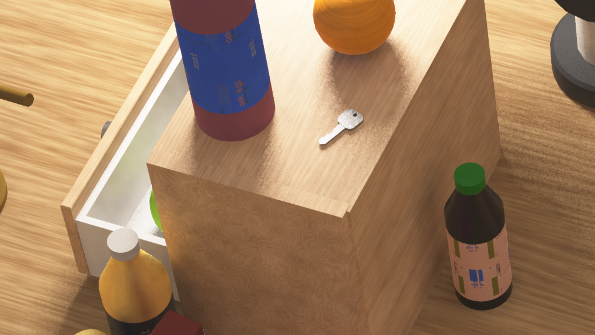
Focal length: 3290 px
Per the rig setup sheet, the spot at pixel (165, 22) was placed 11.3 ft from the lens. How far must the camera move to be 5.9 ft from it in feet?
5.4 ft
